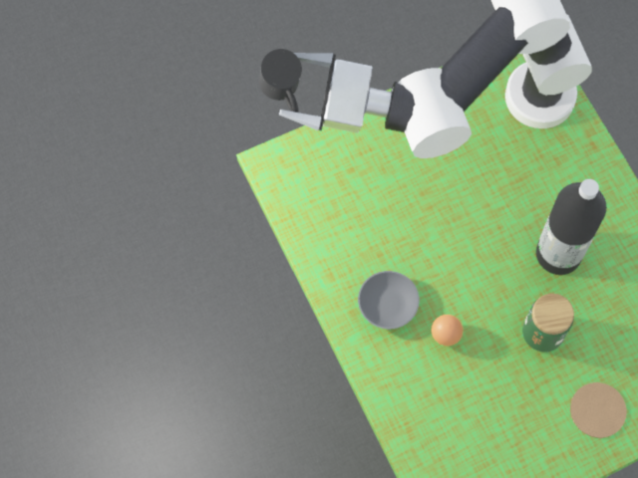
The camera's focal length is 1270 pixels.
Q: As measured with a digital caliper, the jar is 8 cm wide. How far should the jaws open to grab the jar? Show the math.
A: Physical size ≈ 8.0 cm (given)
So the width is 8.0 cm.
